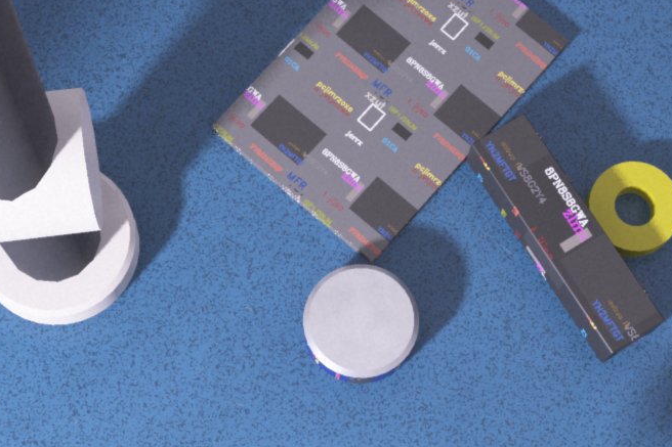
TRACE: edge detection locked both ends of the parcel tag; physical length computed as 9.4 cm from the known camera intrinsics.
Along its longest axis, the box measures 18.9 cm.
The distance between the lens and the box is 118 cm.
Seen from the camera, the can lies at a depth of 116.5 cm.
